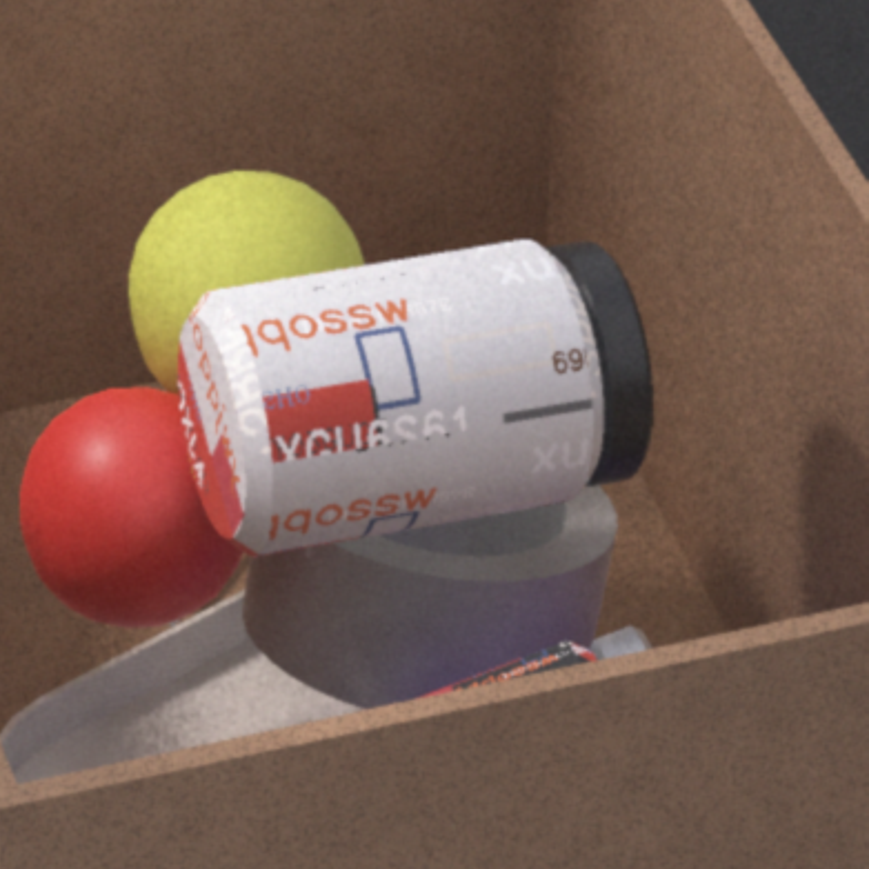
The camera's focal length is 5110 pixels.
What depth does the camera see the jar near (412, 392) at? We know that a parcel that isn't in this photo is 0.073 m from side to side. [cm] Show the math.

Physical span ≈ 7.5 cm
Edge pixels: (394, 260), (438, 523)
Span in the image = √((438 − 394)² + (523 − 260)²) = 267 px
Distance from the camera = focal length × physical span ÷ span in the image = 5110 × 7.5 ÷ 267 = 143.5 cm
